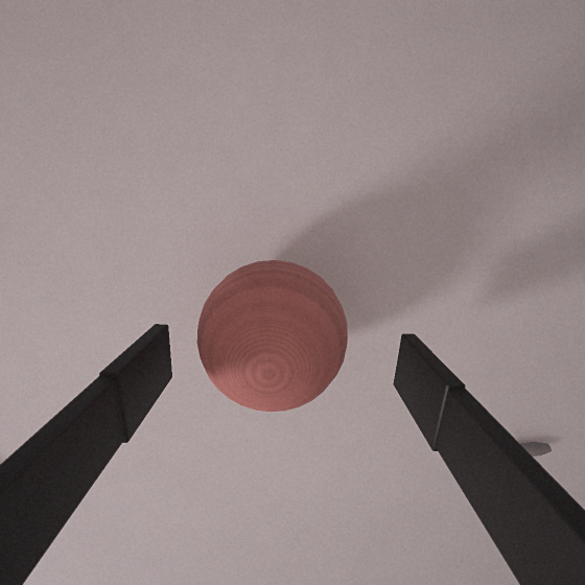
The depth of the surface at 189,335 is 16.9 cm.
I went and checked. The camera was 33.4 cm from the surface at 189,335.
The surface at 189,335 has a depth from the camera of 33.4 cm.
